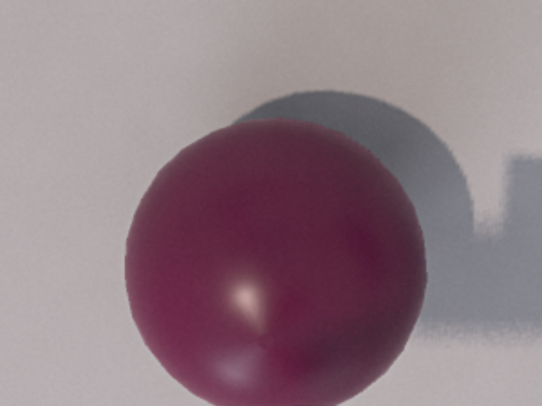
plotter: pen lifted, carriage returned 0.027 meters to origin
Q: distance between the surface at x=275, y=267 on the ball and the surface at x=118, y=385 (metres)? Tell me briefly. It comes to 0.062 meters.
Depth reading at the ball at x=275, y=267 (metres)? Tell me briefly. Roughly 0.131 meters.
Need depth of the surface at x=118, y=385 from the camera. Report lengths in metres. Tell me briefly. I'd estimate 0.183 meters.
